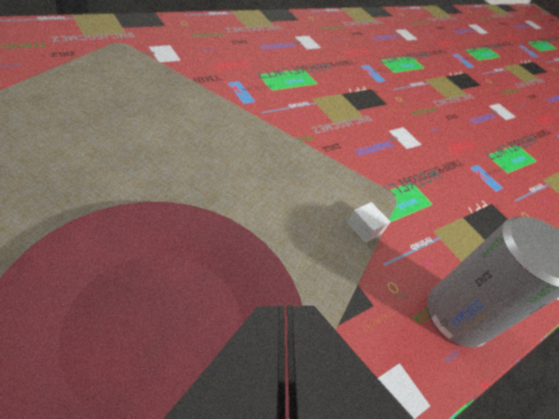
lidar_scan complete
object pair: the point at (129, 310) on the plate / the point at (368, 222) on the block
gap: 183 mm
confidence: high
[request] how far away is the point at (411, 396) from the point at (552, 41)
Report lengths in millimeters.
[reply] 824
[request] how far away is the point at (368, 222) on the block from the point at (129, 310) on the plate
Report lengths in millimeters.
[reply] 183
